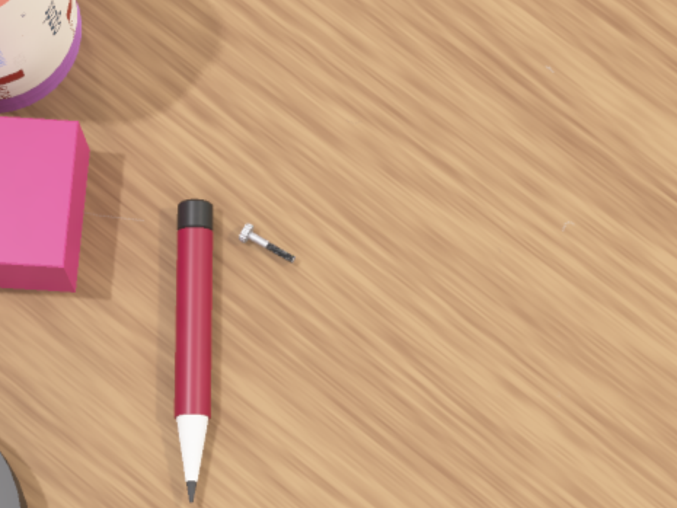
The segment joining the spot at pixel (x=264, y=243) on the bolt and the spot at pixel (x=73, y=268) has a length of 6.9 cm.
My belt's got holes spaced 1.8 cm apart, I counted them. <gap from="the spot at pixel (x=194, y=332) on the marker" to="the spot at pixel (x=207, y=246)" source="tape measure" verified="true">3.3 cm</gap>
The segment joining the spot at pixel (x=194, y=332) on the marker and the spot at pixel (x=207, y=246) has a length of 3.3 cm.
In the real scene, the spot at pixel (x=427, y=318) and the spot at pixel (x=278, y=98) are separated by 10.1 cm, point to point.
